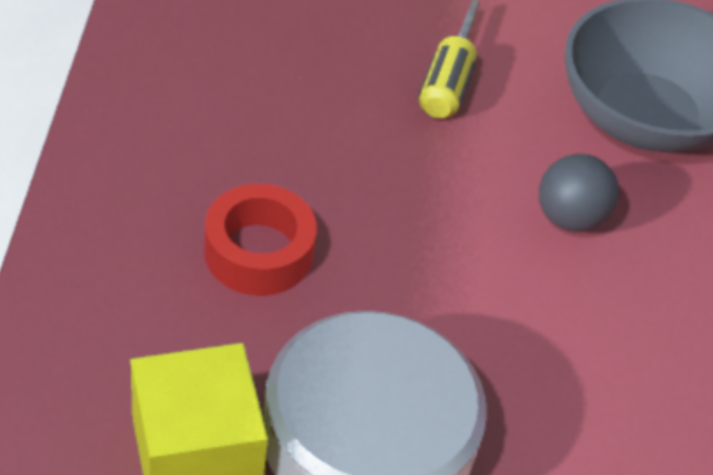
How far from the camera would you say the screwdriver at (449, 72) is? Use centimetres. 67 cm
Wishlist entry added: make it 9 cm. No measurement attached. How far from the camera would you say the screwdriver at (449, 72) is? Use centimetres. 67 cm
